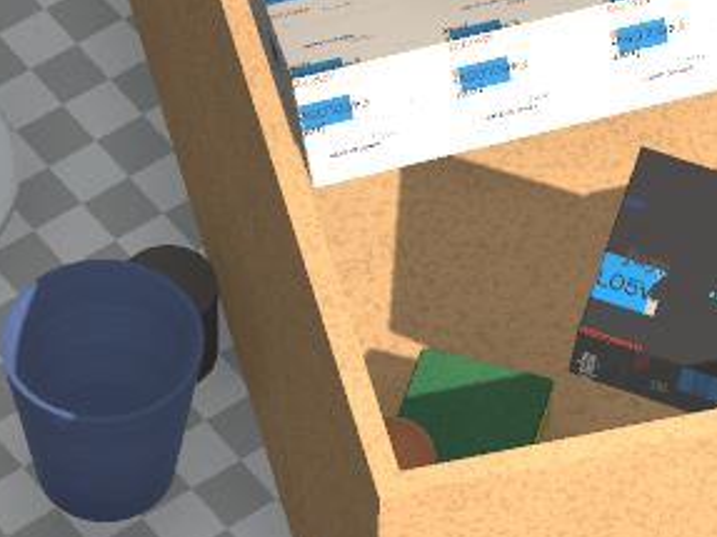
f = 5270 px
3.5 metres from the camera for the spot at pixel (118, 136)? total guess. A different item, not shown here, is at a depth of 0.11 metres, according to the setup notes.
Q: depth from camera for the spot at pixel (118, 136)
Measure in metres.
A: 2.6 metres
